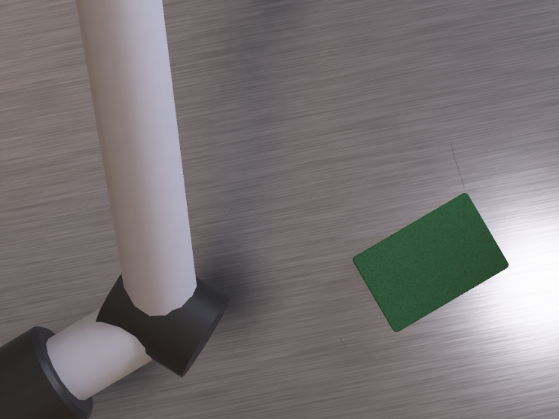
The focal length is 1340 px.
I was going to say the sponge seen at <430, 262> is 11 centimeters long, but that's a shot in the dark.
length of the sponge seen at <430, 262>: 9.5 centimeters
